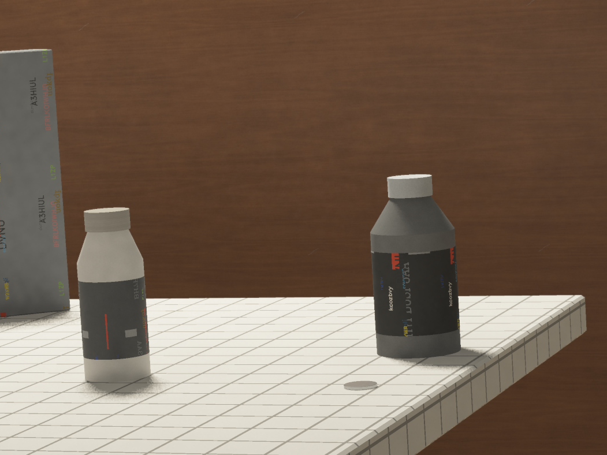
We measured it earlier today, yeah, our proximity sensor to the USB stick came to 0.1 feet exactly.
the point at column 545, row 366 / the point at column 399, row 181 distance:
1.9 feet
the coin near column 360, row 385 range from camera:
4.5 feet
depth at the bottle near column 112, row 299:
4.7 feet
